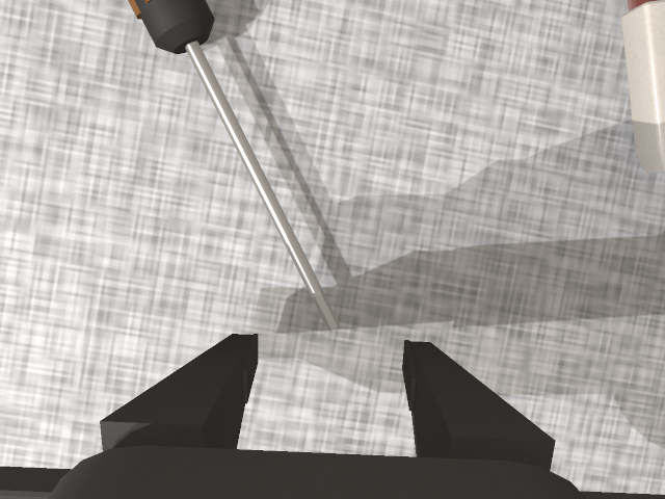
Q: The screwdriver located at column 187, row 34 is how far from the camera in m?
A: The camera is separated from the screwdriver located at column 187, row 34 by 0.137 m.
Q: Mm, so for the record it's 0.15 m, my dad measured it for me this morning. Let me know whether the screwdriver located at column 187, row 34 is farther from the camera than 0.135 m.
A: yes
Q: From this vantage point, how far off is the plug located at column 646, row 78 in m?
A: The distance between the lens and the plug located at column 646, row 78 is 0.166 m.
